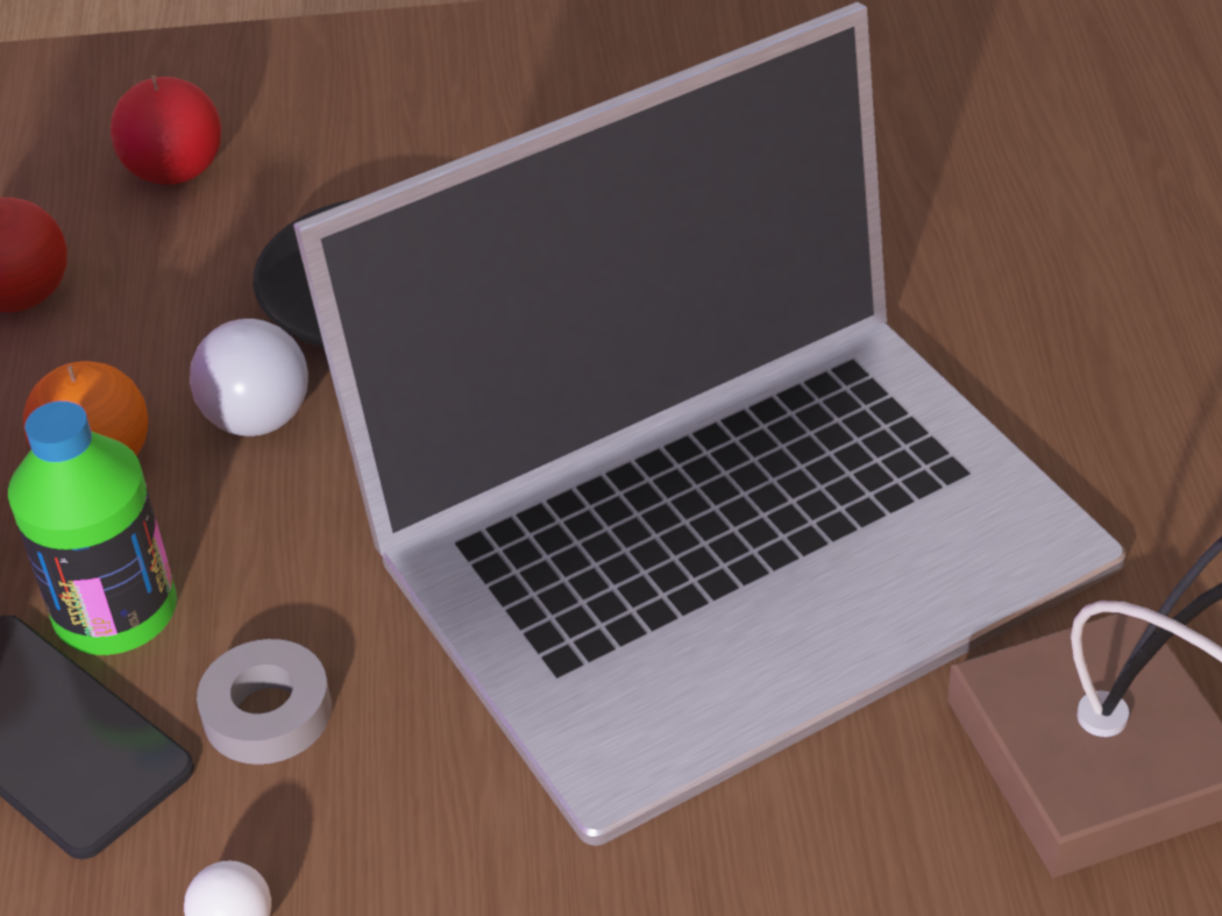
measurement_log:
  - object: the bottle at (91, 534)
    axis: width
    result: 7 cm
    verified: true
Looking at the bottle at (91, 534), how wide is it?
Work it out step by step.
Actual size ≈ 7.0 cm, as given
So the width is 7.0 cm.
